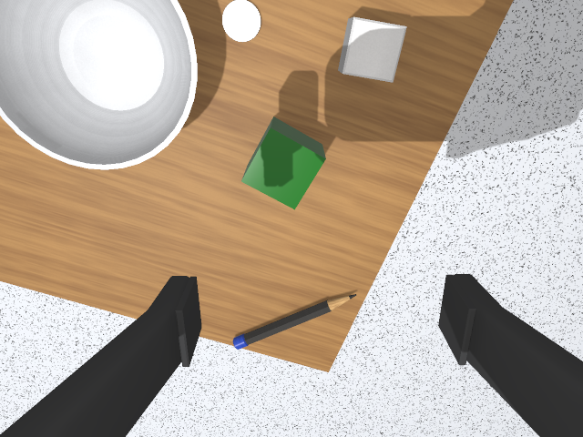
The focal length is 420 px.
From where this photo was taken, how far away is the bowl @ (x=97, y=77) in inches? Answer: Around 9.8 in.
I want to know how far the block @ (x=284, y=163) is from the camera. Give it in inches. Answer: About 9.3 in from the camera.
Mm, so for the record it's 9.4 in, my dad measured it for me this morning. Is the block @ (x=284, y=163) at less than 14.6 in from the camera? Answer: yes
